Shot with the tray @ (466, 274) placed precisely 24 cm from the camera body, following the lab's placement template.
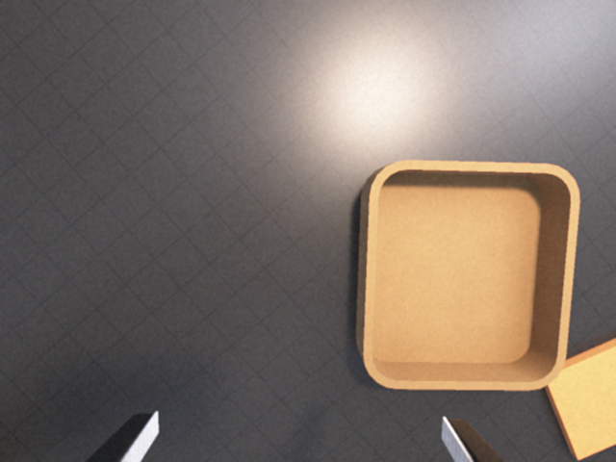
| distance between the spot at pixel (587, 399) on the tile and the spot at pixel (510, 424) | 5 cm |
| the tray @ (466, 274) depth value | 24 cm |
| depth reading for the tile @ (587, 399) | 25 cm |
